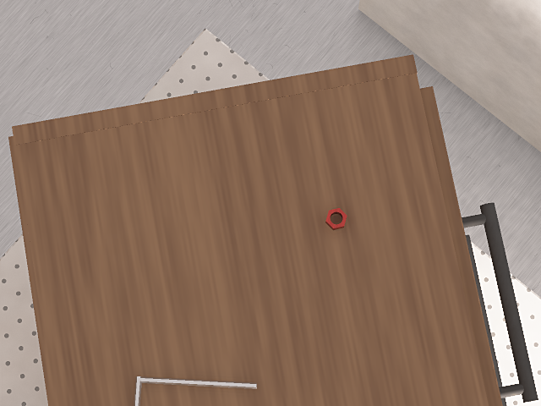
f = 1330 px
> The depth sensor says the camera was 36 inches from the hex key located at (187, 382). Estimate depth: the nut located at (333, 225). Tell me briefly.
The camera is separated from the nut located at (333, 225) by 36.7 inches.
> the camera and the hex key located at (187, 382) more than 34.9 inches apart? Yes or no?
yes
